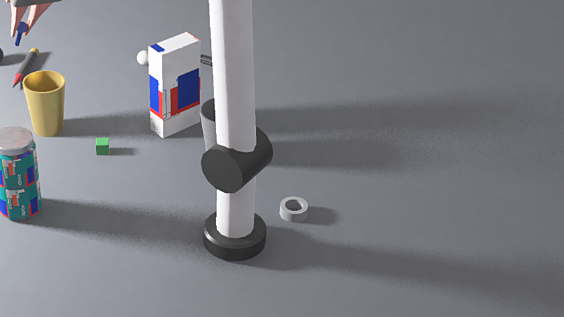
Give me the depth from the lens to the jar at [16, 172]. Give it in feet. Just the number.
5.7
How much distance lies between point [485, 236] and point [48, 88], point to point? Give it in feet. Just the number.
2.8
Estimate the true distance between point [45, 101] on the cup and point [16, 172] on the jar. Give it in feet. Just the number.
0.8
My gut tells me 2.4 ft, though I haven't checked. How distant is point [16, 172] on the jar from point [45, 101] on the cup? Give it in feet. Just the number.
0.8
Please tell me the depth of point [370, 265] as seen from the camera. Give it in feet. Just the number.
5.8
